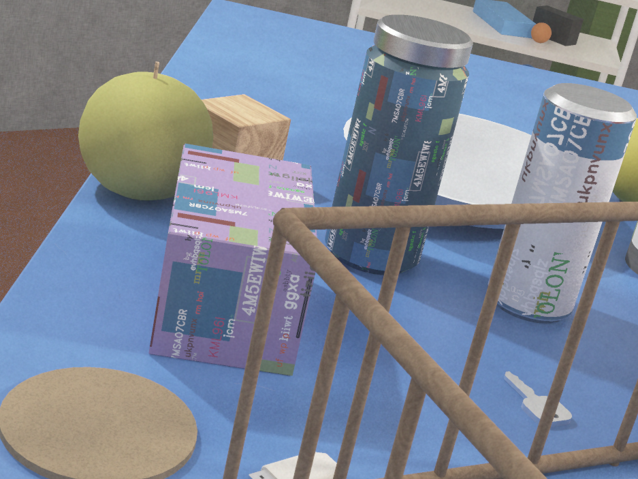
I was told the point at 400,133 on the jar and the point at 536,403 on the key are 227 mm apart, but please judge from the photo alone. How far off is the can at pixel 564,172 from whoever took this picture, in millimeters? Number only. 675
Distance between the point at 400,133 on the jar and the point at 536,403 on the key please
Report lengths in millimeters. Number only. 171
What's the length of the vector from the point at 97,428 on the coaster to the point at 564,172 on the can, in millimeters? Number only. 300
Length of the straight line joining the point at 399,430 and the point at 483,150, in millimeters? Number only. 584
